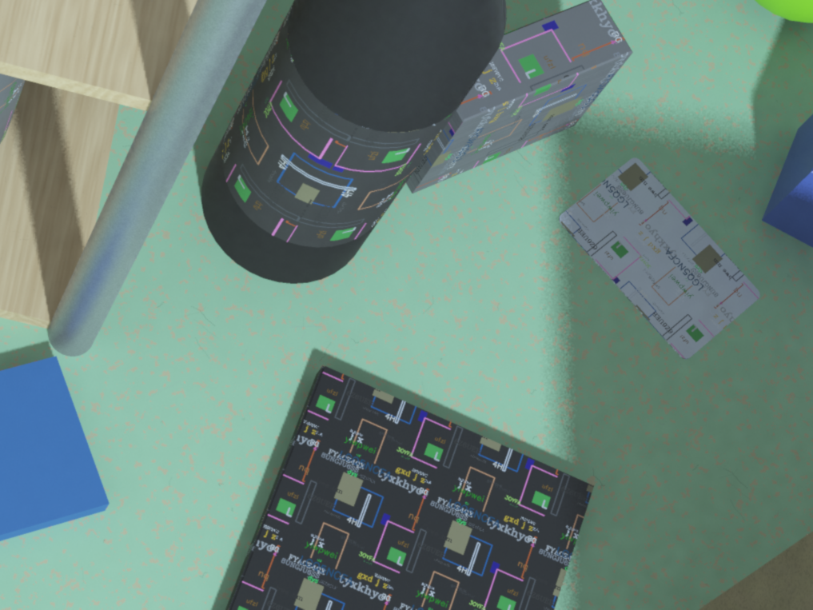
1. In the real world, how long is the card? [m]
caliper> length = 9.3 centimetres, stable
0.093 m.
